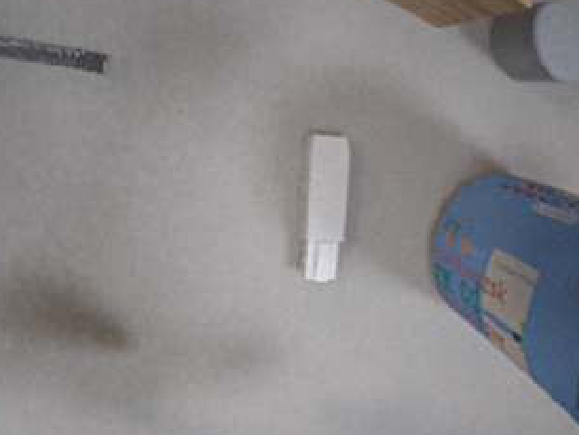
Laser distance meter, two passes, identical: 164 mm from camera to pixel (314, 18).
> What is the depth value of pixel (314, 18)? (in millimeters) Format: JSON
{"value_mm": 164}
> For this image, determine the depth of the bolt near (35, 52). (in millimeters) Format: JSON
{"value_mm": 135}
